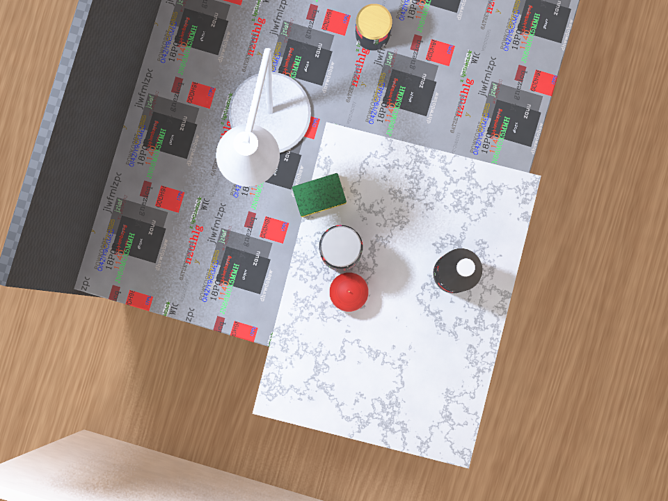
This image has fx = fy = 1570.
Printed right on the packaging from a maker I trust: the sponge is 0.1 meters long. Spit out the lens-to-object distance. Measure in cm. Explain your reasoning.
Real size ≈ 10.0 cm, as given
Endpoints: (297, 201), (342, 188)
Size in the image = √((342 - 297)² + (201 - 188)²) = 47 px
Distance = focal length × real size / size in the image = 1570 × 10.0 / 47 = 334.0 cm
